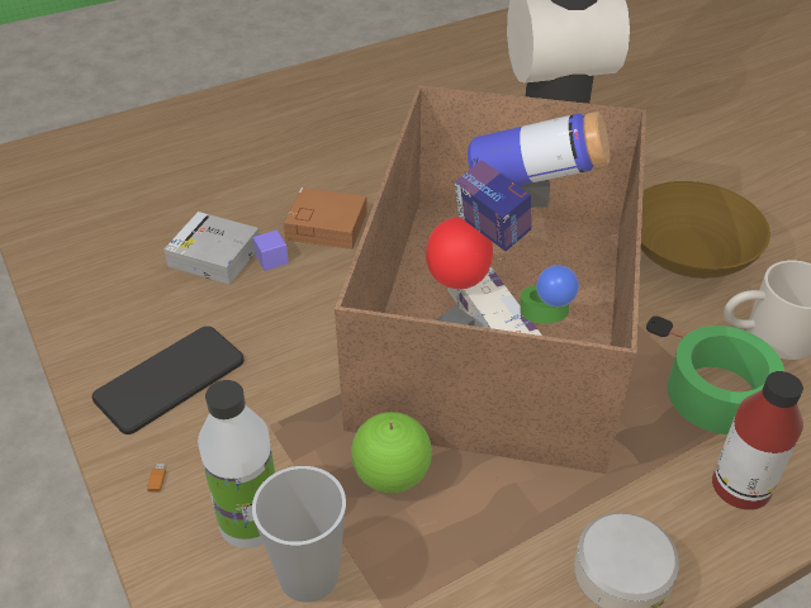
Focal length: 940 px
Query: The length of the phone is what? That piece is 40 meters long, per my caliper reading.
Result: That 40 meters doesn't fit this picture. I'd estimate 0.148 meters.
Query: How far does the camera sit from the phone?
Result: 0.975 meters
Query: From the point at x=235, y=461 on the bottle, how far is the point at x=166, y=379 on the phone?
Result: 0.252 meters
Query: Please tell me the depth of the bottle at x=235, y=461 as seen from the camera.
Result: 0.754 meters
